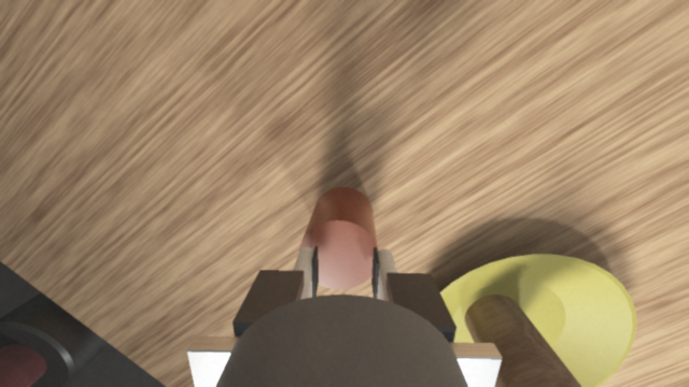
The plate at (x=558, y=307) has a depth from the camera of 0.23 meters.
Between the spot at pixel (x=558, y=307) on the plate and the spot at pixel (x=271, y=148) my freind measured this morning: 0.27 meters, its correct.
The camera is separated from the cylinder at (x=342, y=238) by 0.153 meters.
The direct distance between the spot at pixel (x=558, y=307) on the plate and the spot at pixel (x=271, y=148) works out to 0.27 meters.
